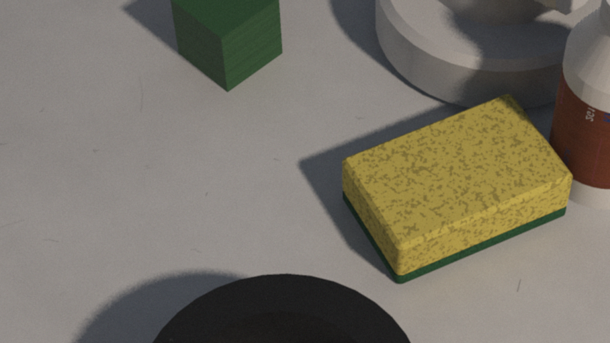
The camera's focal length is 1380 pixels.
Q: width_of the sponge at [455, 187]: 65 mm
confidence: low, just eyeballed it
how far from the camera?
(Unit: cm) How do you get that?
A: Actual size: about 6.2 cm
Edges: (431, 124), (483, 248)
Size in pixels = sqrt((483 - 431)^2 + (248 - 124)^2) = 134 px
Distance from the camera = focal length * actual size / size in pixels = 1380 * 6.2 / 134 = 63.9 cm
